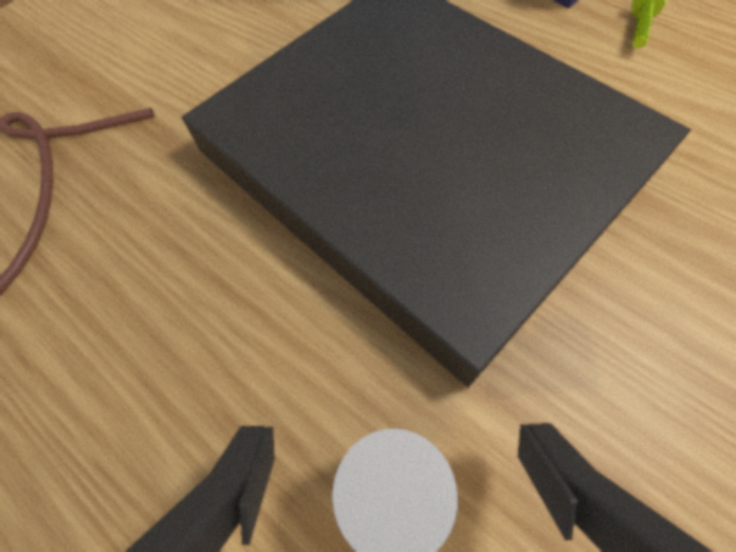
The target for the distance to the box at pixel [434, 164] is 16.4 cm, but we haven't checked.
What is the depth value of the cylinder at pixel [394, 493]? It's about 10.1 cm away.
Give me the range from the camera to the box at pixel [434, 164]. It's 15.9 cm away.
